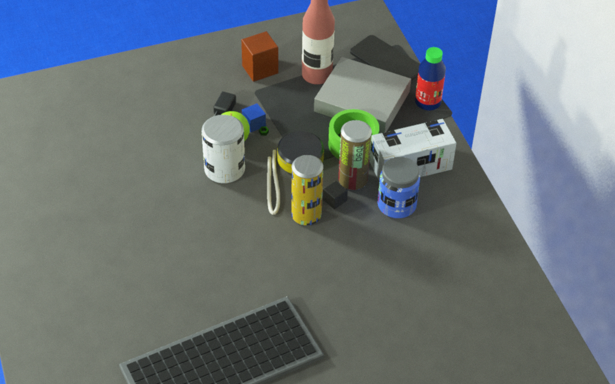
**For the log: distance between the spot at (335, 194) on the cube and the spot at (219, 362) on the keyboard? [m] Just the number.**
0.4

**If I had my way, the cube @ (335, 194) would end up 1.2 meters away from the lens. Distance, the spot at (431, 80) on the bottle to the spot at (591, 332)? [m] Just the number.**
0.7

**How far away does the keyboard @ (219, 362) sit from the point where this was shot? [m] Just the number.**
1.9

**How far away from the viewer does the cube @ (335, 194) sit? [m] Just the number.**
2.1

